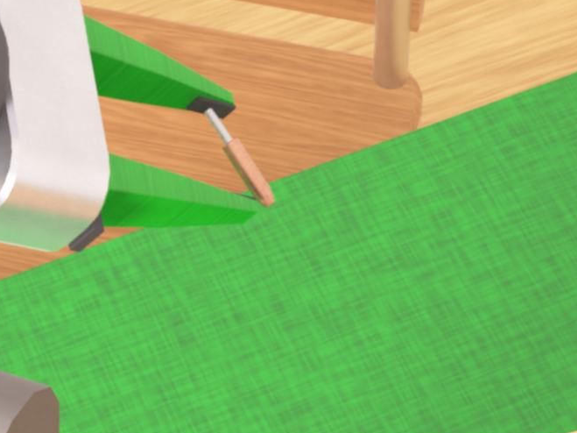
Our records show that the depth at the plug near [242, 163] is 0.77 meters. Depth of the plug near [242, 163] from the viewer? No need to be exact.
0.77 meters, as you mentioned.

